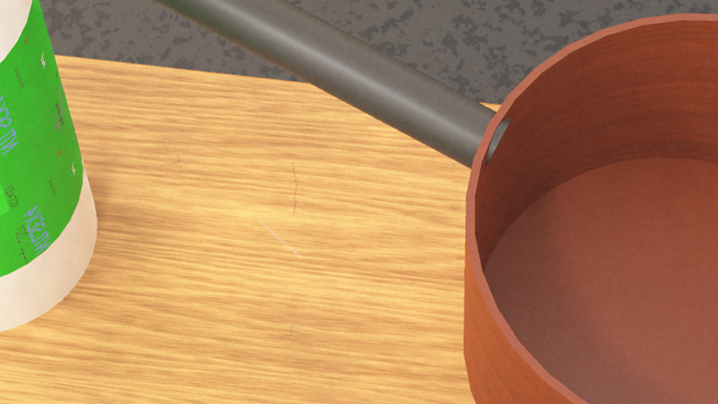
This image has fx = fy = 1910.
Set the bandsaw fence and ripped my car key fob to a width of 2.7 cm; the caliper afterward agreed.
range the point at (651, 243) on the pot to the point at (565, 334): 5.3 cm
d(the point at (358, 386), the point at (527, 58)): 97 cm
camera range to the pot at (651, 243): 73.8 cm
